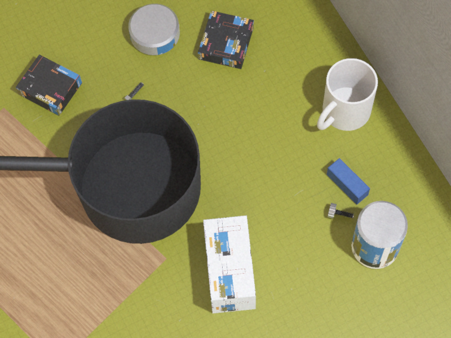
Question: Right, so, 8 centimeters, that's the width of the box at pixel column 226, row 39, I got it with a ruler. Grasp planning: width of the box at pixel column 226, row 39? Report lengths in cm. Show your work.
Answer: Real size = 8.0 cm (given)
Answer: 8.0 cm
